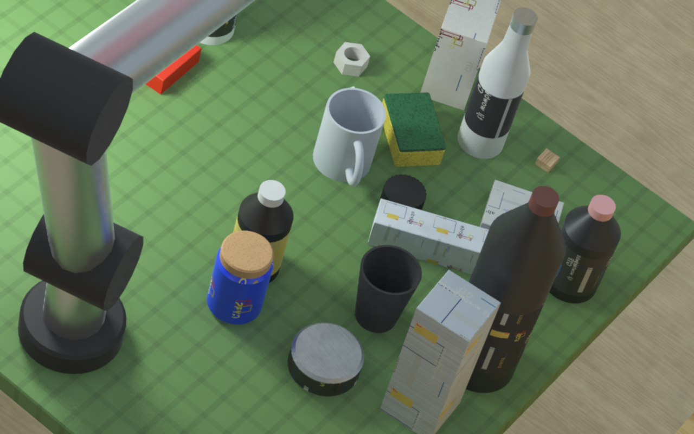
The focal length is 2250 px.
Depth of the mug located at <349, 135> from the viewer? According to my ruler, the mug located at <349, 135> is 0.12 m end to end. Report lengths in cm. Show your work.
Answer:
True span = 12.0 cm (from the question)
Edges: (334, 180), (362, 89)
Span in pixels = √((362 − 334)² + (180 − 89)²) = 95 px
Distance from the camera = focal length × true span ÷ span in pixels = 2250 × 12.0 ÷ 95 = 284.2 cm
